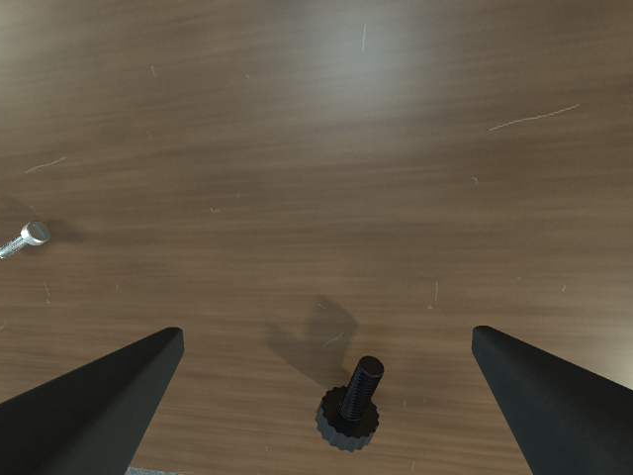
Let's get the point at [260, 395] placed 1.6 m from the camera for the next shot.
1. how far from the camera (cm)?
about 24.9cm
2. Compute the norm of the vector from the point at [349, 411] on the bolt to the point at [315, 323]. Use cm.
about 4.2cm
